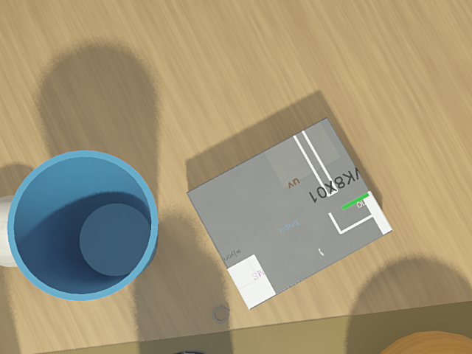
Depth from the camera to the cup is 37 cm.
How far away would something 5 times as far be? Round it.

185 cm

